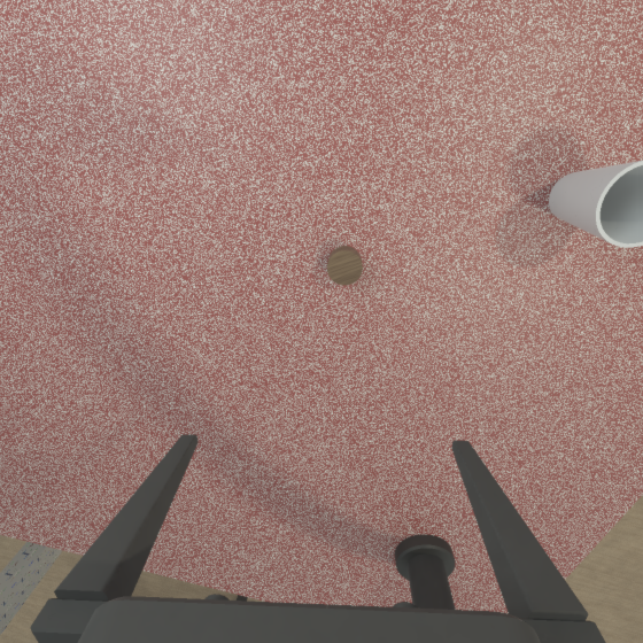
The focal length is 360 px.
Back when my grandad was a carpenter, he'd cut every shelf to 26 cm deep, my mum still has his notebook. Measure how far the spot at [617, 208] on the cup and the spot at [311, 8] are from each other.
33 cm
